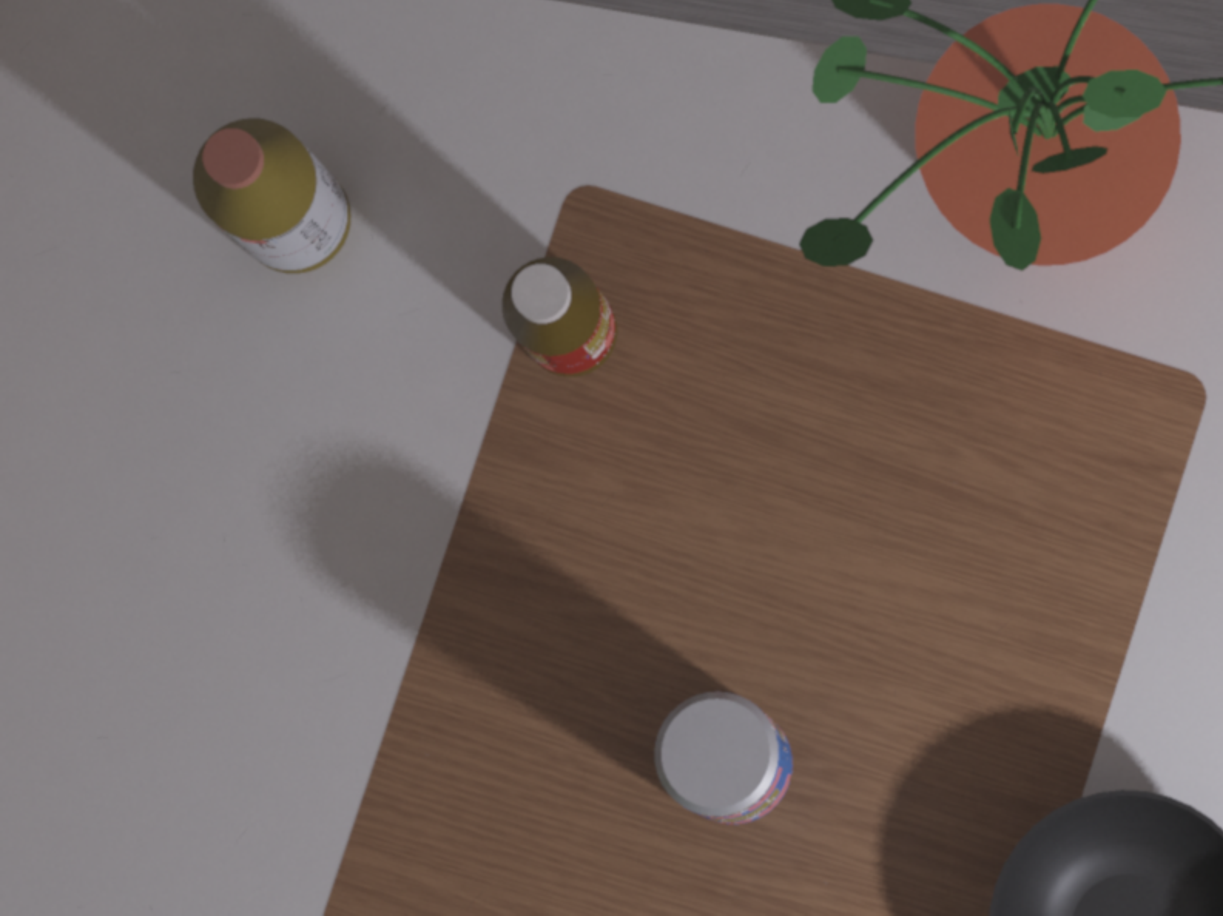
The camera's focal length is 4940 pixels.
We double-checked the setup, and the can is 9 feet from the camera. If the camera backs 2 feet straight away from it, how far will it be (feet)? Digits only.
11
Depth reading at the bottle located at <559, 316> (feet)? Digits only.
9.1
